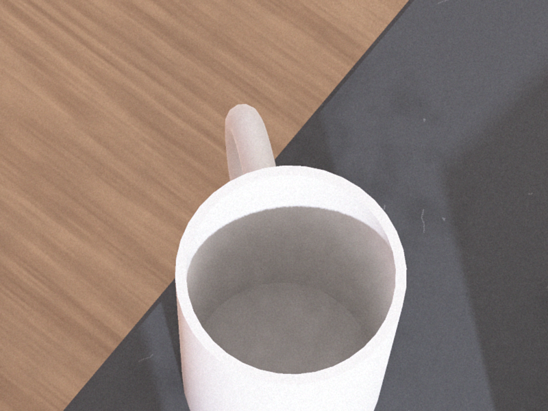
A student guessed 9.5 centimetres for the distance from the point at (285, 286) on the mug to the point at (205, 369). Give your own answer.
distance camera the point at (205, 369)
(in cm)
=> 59 centimetres
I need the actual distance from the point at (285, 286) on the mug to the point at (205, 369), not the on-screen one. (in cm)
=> 9.4 centimetres
